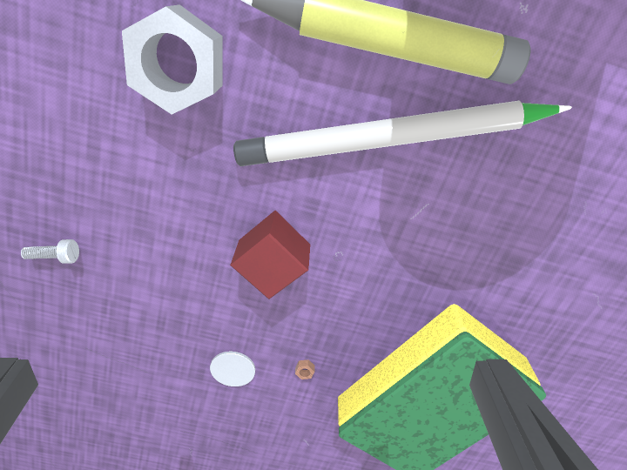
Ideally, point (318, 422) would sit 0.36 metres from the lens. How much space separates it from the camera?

0.279 metres

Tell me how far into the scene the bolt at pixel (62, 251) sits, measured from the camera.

0.212 metres

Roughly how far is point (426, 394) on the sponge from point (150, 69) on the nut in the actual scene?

0.192 metres

